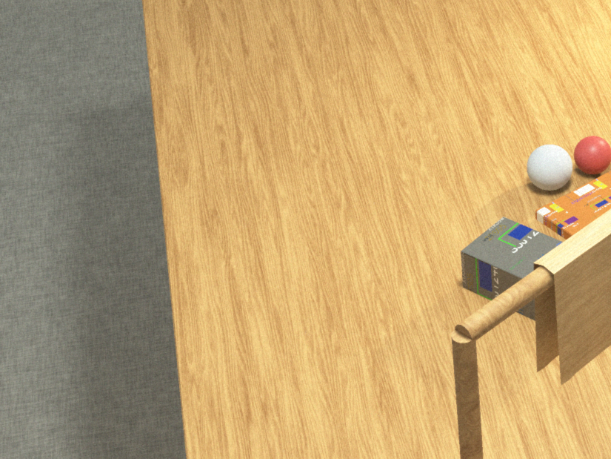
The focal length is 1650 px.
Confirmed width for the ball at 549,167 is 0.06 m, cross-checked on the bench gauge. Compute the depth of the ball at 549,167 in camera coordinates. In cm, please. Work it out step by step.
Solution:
Actual size ~ 6.0 cm, as given
Edge pixels: (526, 167), (572, 167)
Size in the image = 572 - 526 = 46 px
Depth = focal length * actual size / size in the image = 1650 * 6.0 / 46 = 215.2 cm
